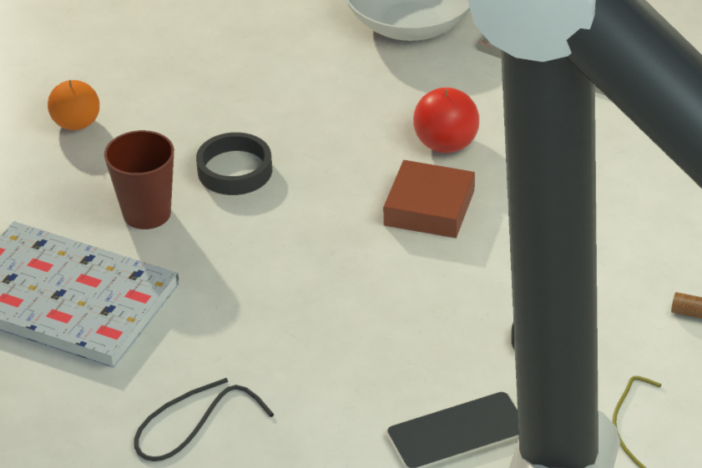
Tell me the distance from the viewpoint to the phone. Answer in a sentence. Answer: The scene depth at the phone is 8 ft.
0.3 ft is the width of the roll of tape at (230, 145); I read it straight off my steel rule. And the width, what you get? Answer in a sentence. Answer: The roll of tape at (230, 145) has a width of 0.3 ft.
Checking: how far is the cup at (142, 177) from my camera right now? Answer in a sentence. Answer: The cup at (142, 177) has a depth from the camera of 8.5 ft.
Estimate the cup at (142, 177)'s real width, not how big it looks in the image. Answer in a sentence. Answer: In reality, the cup at (142, 177) is 0.2 ft wide.
